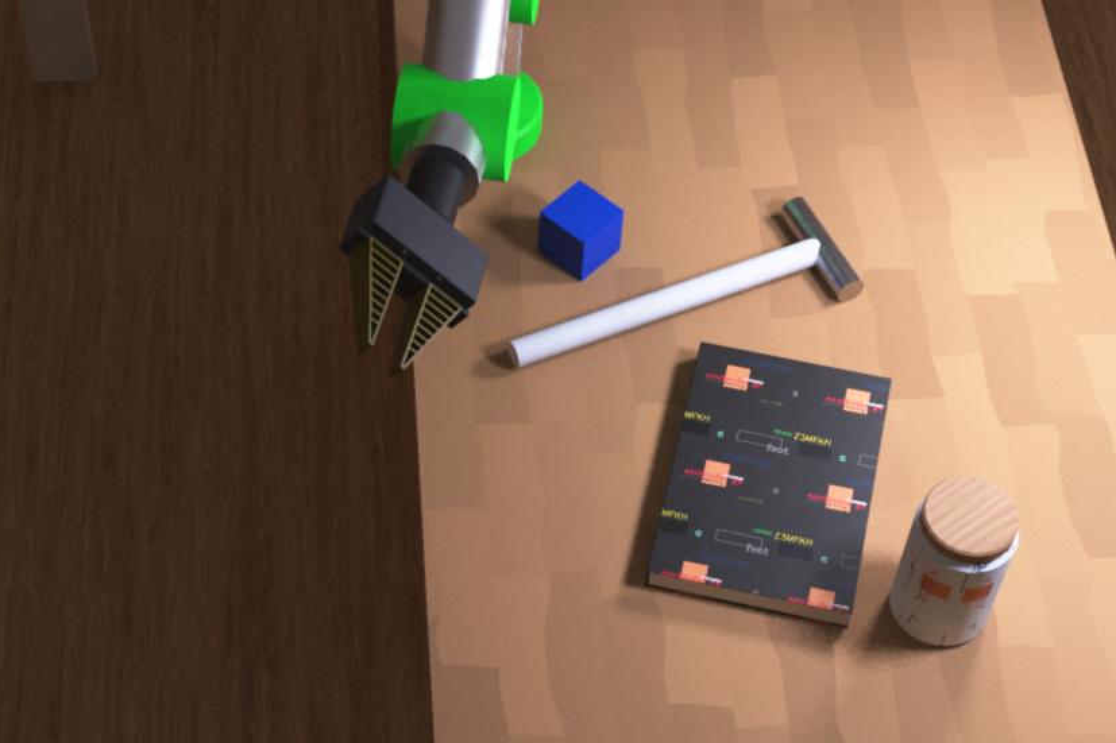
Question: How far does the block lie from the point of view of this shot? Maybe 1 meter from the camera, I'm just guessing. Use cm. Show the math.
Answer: Real size: about 7.7 cm
Endpoints: (546, 206), (613, 254)
Apparent size = sqrt((613 - 546)^2 + (254 - 206)^2) = 82 px
Focal length: about 2180 px
Depth = focal length * real size / apparent size = 2180 * 7.7 / 82 = 204.7 cm
